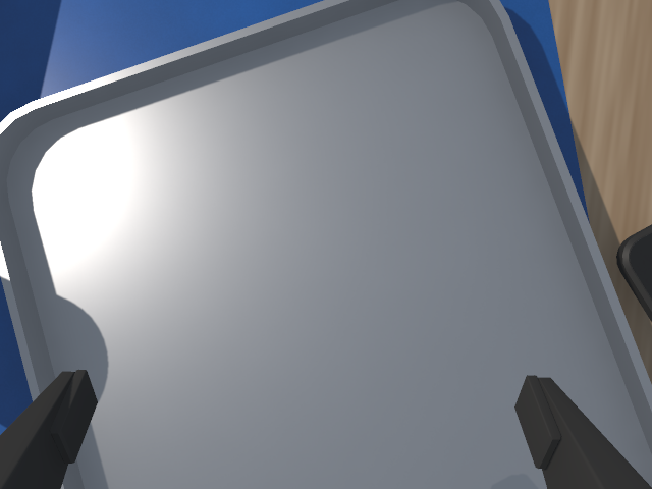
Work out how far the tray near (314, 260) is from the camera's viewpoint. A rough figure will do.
about 23 cm
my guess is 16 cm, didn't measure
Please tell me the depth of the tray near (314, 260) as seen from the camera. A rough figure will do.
about 23 cm
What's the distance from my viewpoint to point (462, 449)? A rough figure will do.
about 22 cm
